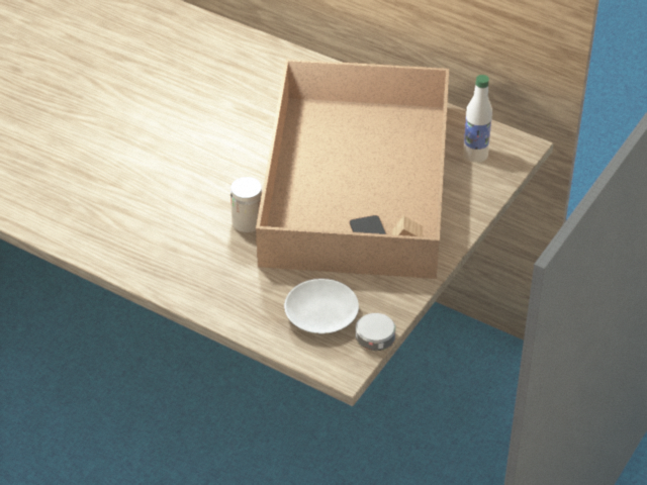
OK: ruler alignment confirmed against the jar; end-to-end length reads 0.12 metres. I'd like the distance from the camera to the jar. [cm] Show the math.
Real size ≈ 12.0 cm (your figure)
Opposite edges: (240, 231), (248, 178)
Size in the image = sqrt((248 - 240)^2 + (231 - 178)^2) = 54 px
Focal length ≈ 1600 px
Depth = focal length * real size / size in the image = 1600 * 12.0 / 54 = 355.6 cm
